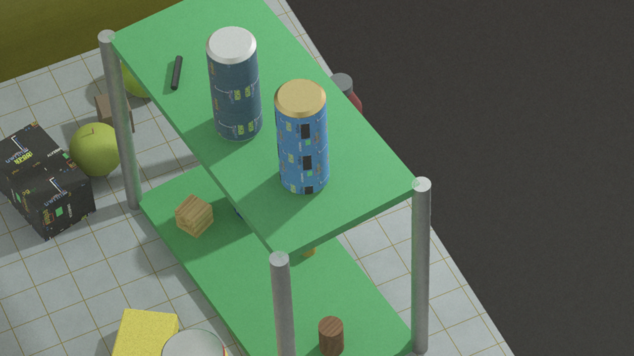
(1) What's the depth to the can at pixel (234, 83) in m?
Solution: Roughly 2.1 metres.
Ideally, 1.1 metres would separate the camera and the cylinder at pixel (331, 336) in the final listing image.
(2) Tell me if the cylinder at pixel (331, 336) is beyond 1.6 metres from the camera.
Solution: yes
